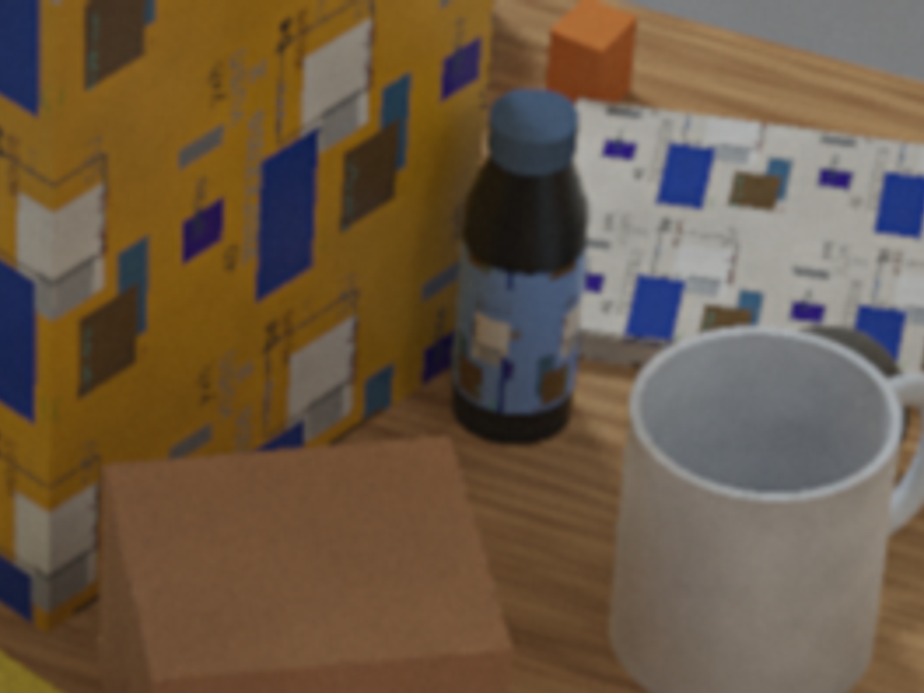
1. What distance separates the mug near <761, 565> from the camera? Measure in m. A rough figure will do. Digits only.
2.1
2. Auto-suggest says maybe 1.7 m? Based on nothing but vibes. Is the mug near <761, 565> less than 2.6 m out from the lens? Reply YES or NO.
YES
